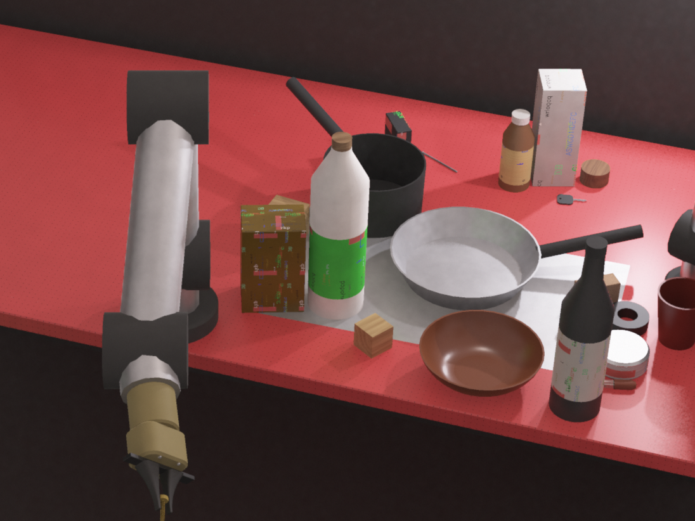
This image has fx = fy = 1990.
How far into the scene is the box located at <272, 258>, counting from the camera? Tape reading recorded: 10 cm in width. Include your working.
Actual size = 10.0 cm (from the question)
Edge pixels: (240, 258), (305, 258)
Size in pixels = 305 - 240 = 65 px
Distance = focal length · actual size / size in pixels = 1990 · 10.0 / 65 = 306.2 cm
